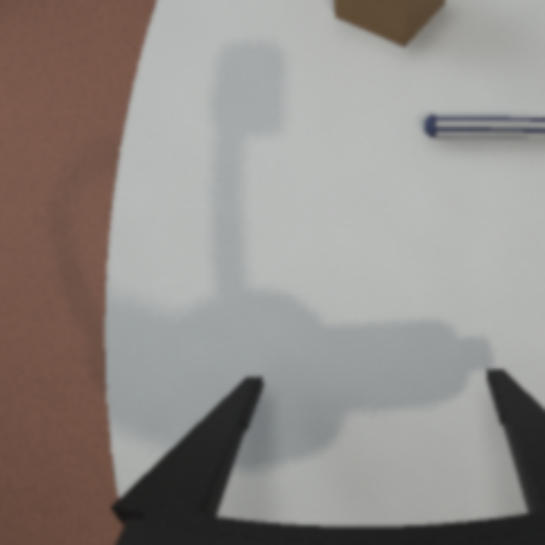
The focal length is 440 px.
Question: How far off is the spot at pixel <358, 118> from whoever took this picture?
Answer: 7.8 in.

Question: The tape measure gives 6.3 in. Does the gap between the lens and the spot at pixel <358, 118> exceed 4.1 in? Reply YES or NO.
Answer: YES.

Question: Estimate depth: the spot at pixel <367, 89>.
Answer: 6.4 in.

